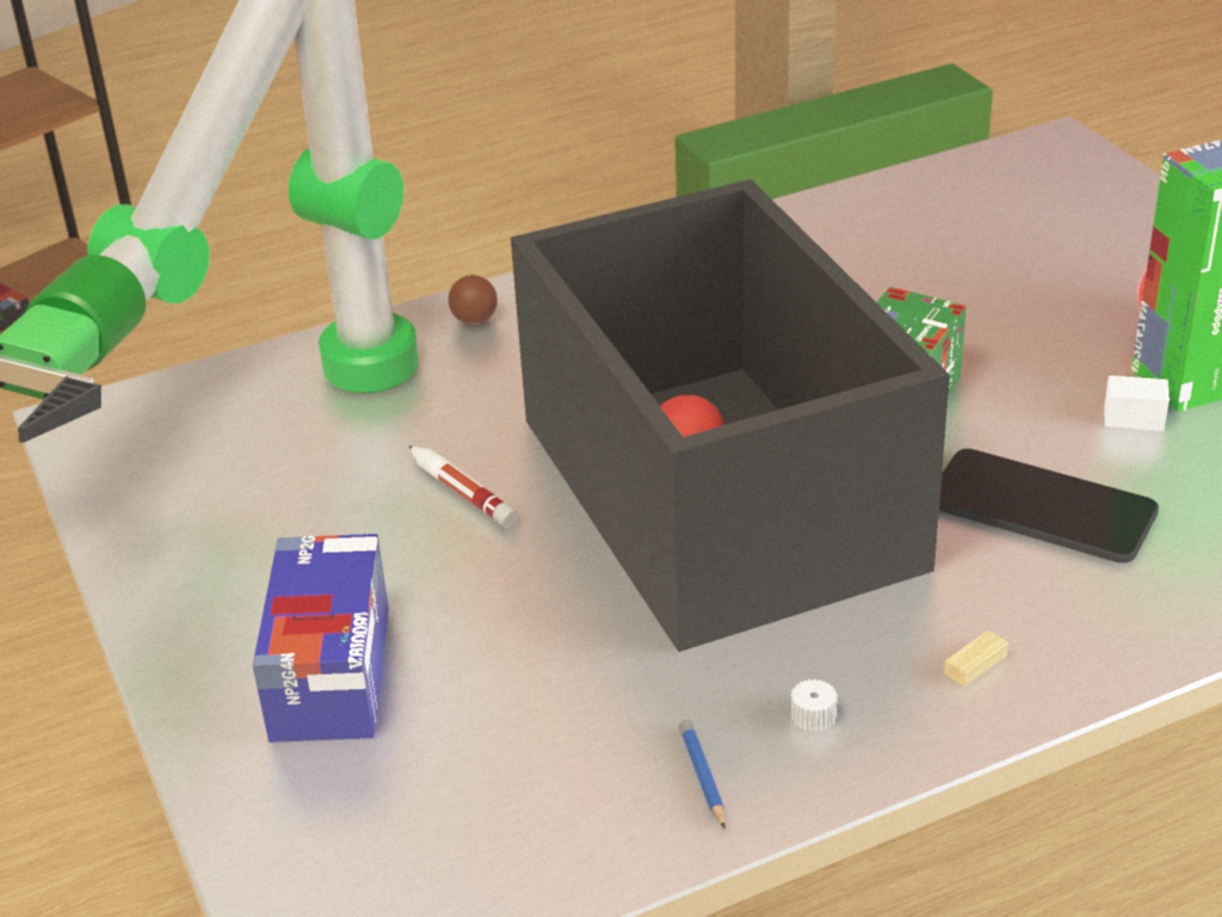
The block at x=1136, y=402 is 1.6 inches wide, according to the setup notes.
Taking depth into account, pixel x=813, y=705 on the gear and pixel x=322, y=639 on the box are 10.9 inches apart.
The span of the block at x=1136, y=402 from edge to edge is 1.6 inches.
